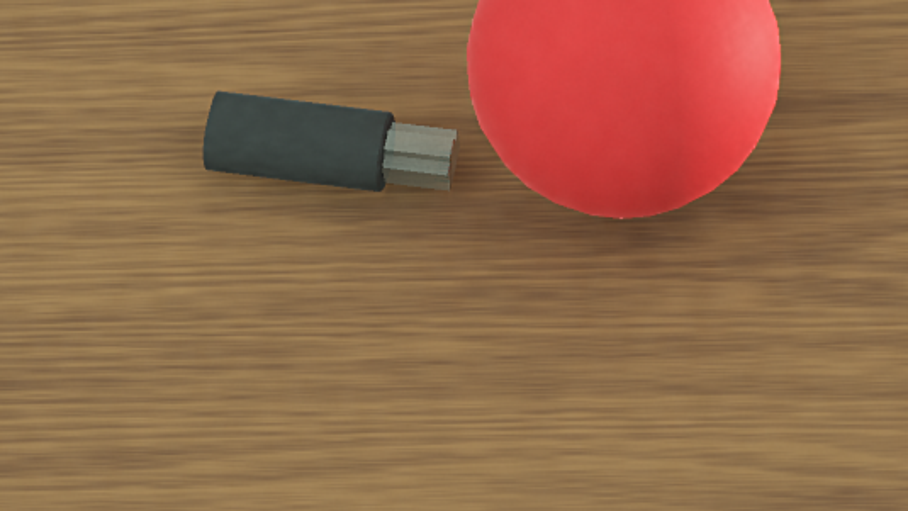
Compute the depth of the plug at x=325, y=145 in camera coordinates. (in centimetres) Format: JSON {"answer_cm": 85.2}
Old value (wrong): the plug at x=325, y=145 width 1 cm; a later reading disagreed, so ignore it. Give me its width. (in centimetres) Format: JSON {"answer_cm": 1.7}
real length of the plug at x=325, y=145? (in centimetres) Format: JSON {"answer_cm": 5.5}
